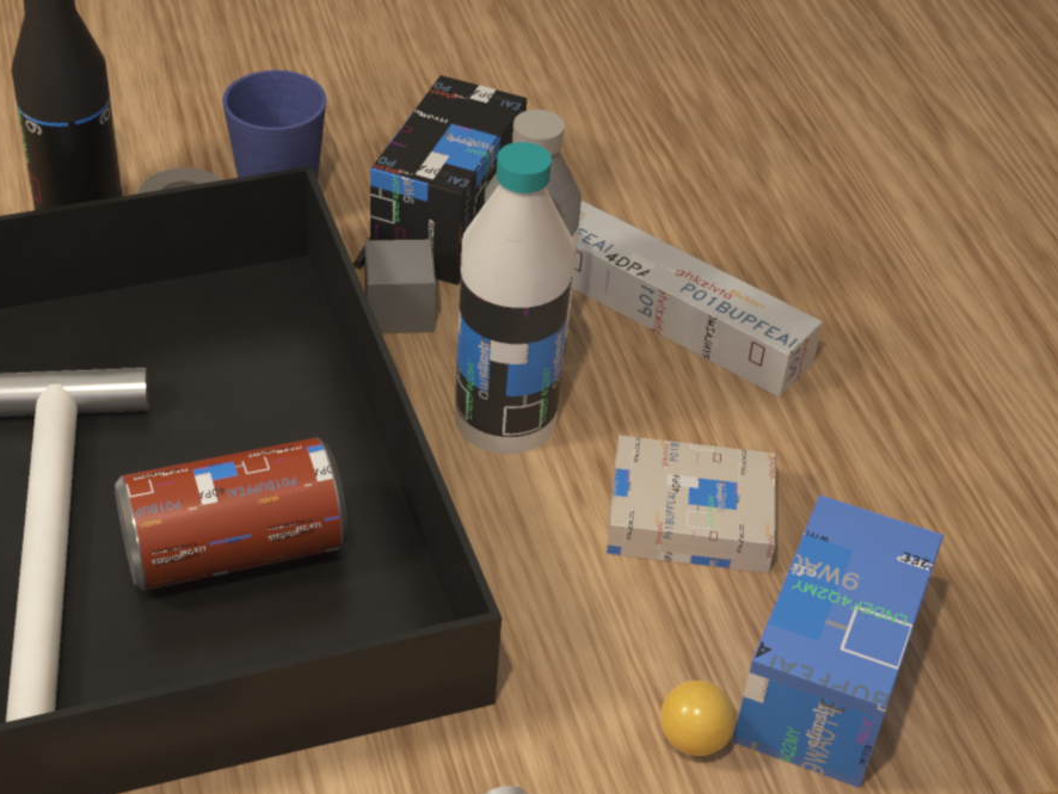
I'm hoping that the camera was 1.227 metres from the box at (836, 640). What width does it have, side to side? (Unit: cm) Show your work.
Depth ≈ 93.6 cm
Edge pixels: (769, 617), (900, 661)
Apparent size = √((900 - 769)² + (661 - 617)²) = 138 px
Focal length ≈ 1810 px
Physical size = depth × apparent size / focal length = 93.6 × 138 / 1810 = 7.1 cm
